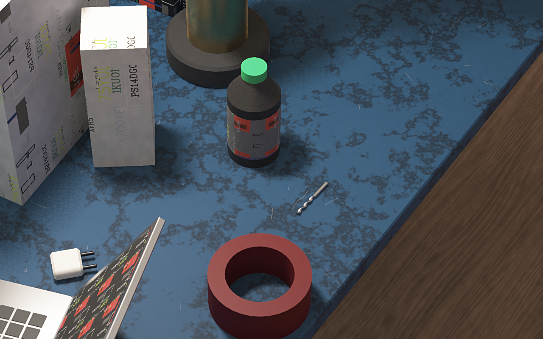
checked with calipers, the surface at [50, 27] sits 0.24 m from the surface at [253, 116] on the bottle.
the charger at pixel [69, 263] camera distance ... 1.51 m
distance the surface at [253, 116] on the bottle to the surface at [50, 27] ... 0.24 m
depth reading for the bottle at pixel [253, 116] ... 1.56 m
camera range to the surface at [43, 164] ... 1.59 m
